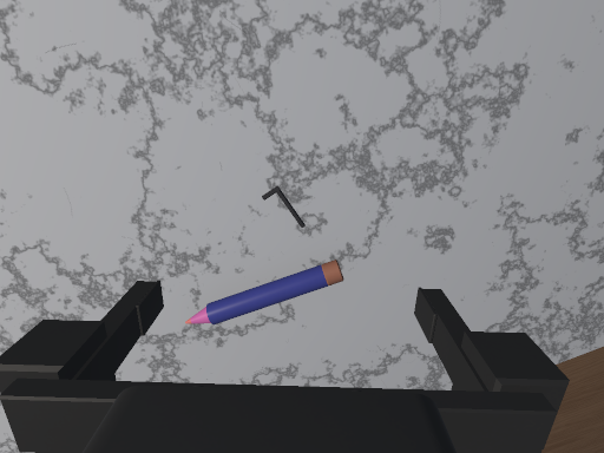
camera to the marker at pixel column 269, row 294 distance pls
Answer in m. 0.254 m
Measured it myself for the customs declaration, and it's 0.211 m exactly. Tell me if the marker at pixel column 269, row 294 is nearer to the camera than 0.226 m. Yes
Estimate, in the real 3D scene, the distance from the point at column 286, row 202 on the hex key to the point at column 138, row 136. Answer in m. 0.089 m
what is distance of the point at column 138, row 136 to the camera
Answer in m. 0.189 m
